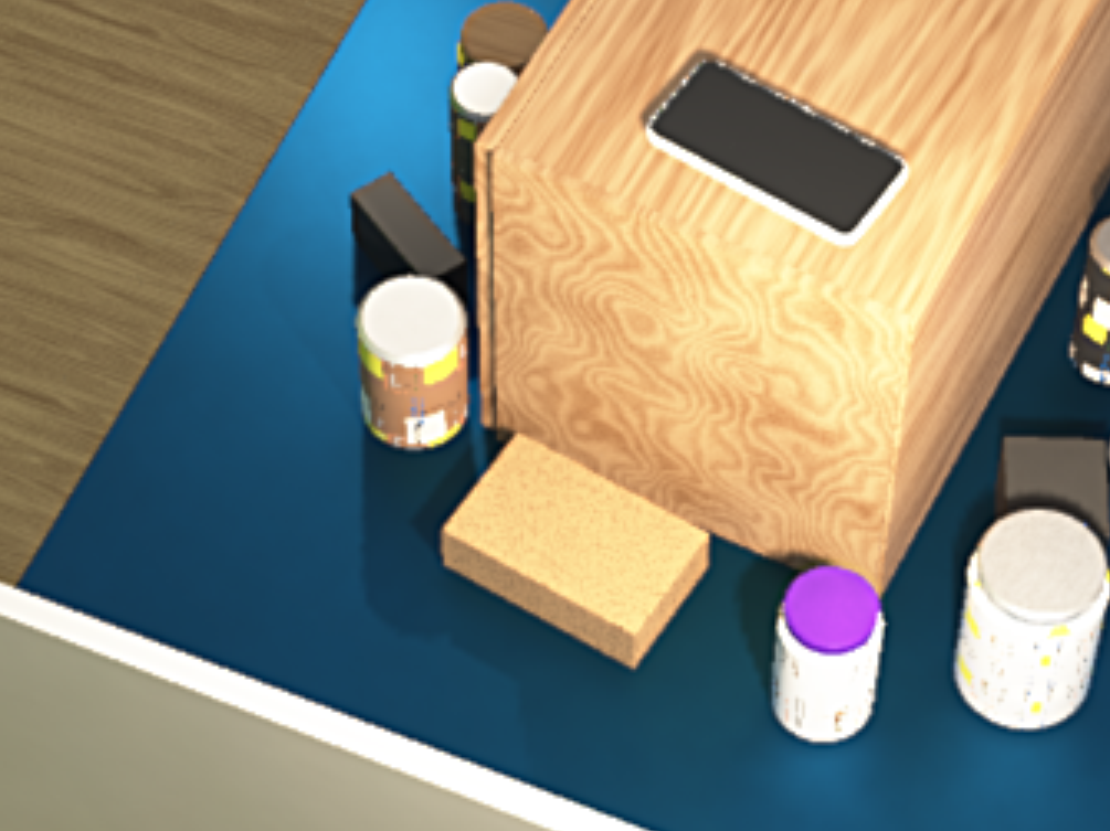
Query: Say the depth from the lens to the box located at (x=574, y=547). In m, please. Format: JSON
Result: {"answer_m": 2.72}
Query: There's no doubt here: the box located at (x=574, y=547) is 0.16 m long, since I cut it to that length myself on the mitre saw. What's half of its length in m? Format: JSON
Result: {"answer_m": 0.08}
